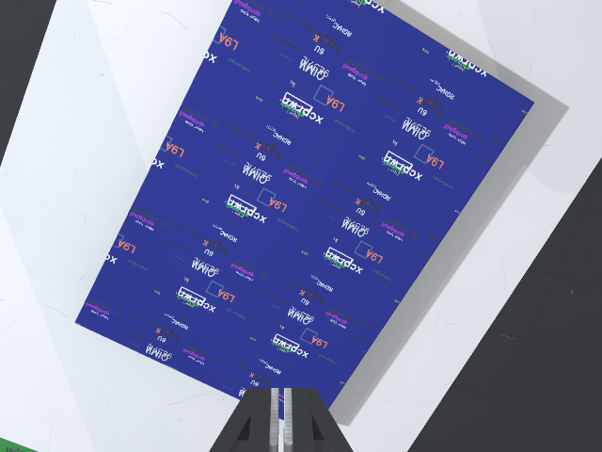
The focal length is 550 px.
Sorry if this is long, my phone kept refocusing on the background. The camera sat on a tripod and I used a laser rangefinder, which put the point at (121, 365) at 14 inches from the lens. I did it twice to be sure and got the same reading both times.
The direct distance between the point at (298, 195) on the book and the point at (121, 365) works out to 7 inches.
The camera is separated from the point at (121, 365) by 14 inches.
